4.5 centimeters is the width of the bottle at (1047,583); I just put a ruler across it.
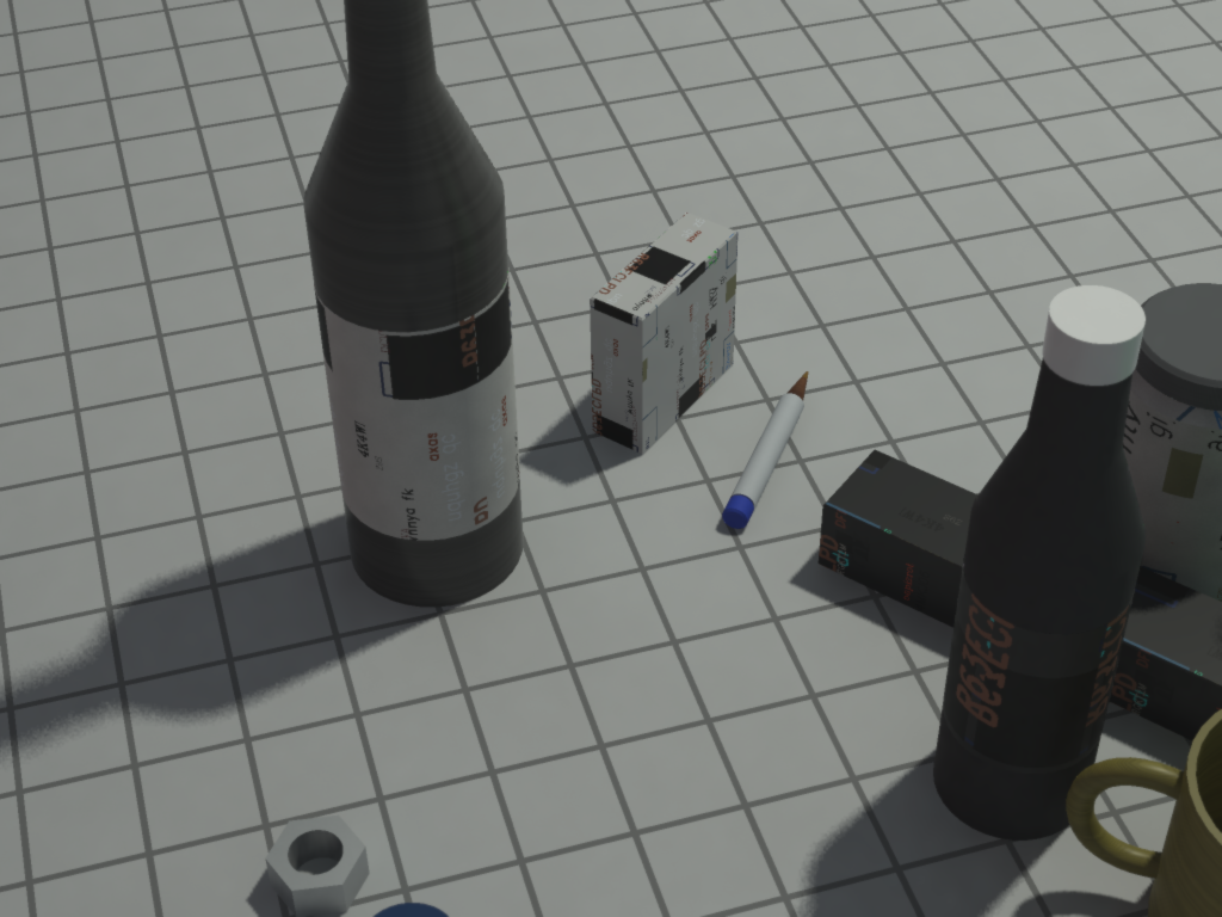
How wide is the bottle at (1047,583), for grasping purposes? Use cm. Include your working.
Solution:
Physical size = 4.5 cm (your figure)
Answer: 4.5 cm
